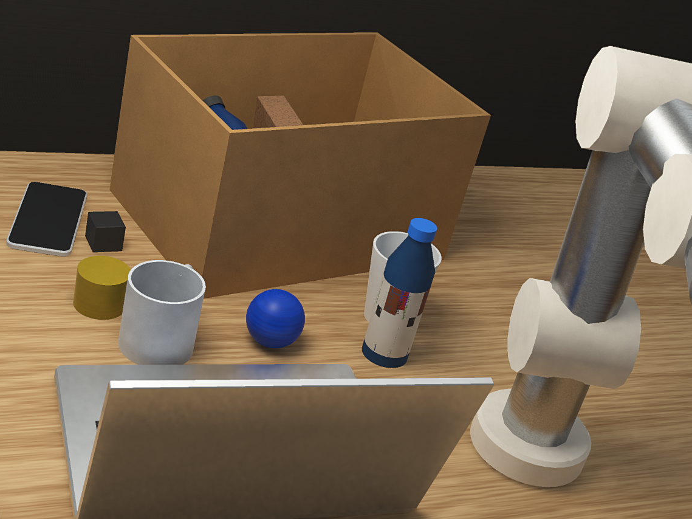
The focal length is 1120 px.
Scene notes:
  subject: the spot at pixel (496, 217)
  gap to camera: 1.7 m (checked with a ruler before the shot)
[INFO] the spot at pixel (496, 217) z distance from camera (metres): 1.7
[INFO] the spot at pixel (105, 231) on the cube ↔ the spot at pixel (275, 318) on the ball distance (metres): 0.26
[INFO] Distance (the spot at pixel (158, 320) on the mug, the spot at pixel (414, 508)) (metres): 0.33
